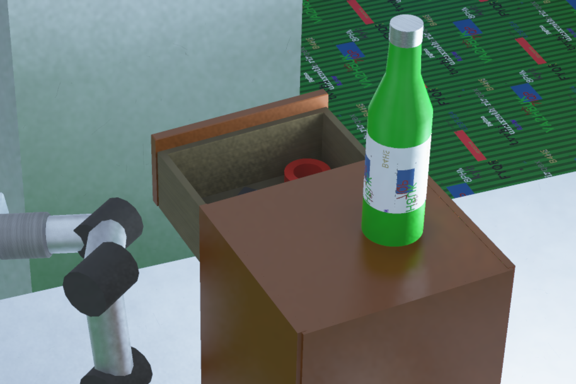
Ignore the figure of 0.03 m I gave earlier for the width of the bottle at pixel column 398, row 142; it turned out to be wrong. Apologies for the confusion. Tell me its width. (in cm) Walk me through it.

Depth: about 170.2 cm
Edges: (366, 128), (430, 132)
Size in pixels = sqrt((430 - 366)^2 + (132 - 128)^2) = 64 px
Focal length: about 1830 px
Real size = depth * size in pixels / focal length = 170.2 * 64 / 1830 = 6.0 cm
